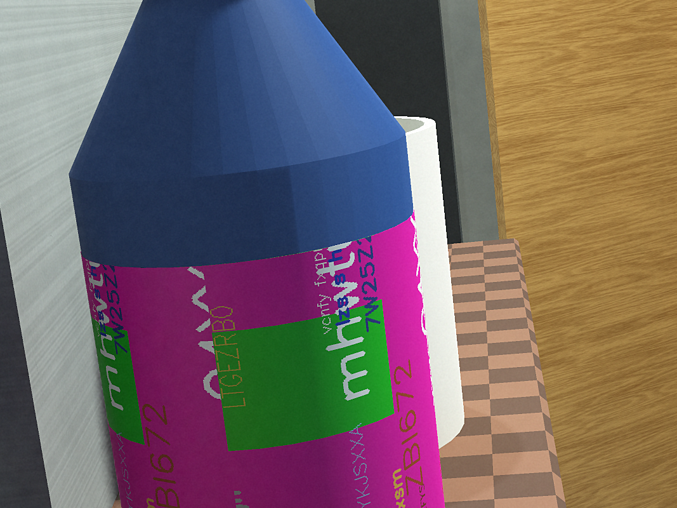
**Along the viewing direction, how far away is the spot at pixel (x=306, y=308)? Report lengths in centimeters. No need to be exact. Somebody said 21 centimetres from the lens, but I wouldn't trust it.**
20 centimetres.

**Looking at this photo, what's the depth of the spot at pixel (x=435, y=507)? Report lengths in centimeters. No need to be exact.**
22 centimetres.

